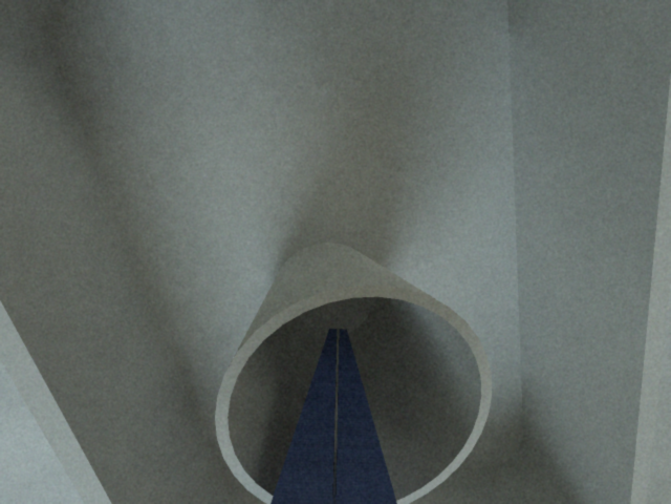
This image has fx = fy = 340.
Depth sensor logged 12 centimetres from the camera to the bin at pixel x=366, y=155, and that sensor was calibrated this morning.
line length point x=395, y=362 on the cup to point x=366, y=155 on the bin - 7 centimetres
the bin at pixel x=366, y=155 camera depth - 12 centimetres
